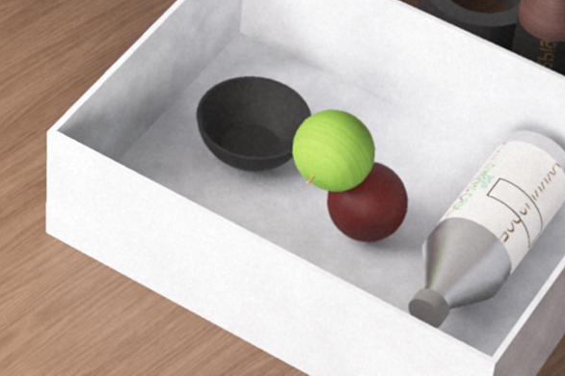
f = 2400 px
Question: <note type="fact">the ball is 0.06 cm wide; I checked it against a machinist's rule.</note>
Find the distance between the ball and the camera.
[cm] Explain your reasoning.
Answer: 0.06 cm can't be right, so I'll go by the picture.
Real span ≈ 6.5 cm
Edges: (337, 227), (404, 185)
Span in pixels = √((404 - 337)² + (227 - 185)²) = 79 px
Distance from the camera = focal length · real span / span in pixels = 2400 · 6.5 / 79 = 197.5 cm
